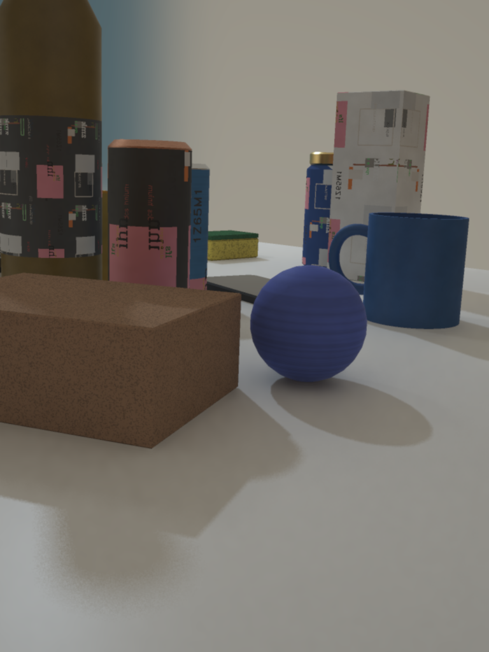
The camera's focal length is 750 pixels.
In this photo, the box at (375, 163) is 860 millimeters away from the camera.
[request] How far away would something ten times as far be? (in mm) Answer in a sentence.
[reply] It works out to 8600 millimeters.
